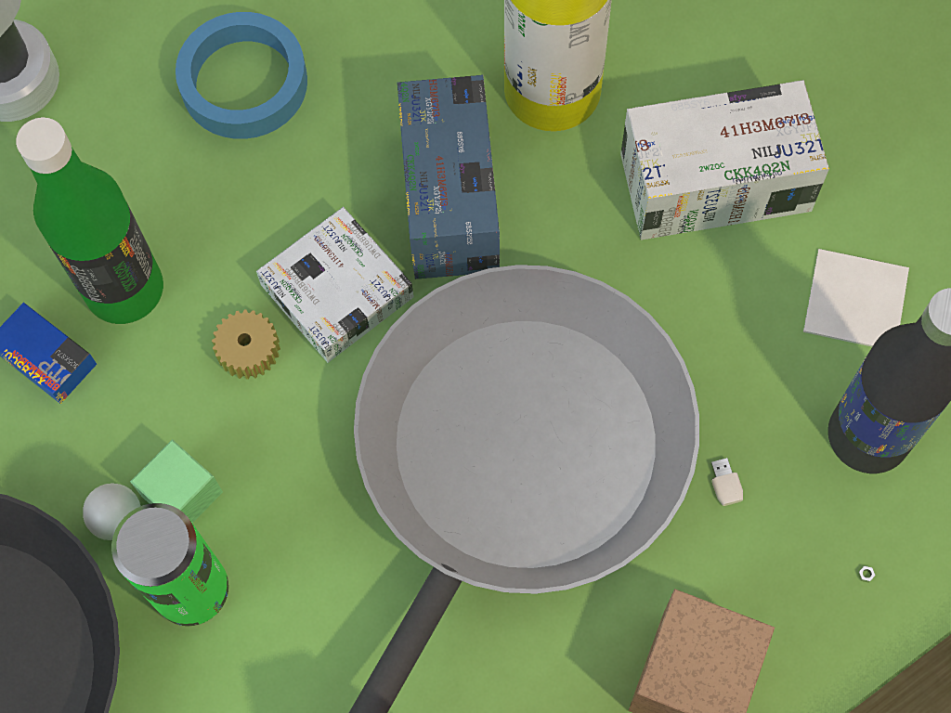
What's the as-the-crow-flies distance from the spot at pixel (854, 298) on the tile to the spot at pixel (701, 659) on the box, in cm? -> 31.9 centimetres
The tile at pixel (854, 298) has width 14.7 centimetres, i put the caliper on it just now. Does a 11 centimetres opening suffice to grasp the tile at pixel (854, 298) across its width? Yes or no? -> no
